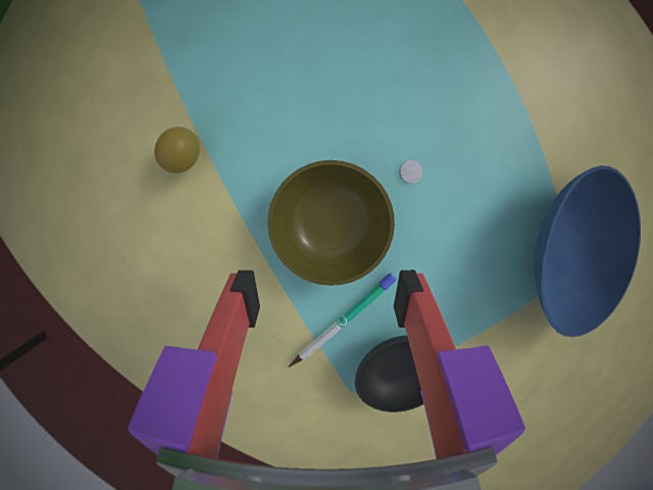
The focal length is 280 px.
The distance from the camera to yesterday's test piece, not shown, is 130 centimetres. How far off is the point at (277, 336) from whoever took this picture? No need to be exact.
About 24 centimetres.
